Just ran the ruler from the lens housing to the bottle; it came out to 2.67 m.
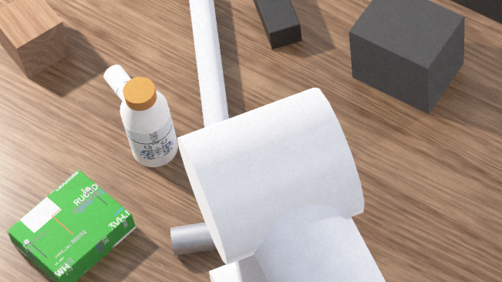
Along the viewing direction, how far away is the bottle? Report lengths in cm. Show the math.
Distance from the camera = 267.0 cm, as given
So the depth is 267.0 cm.
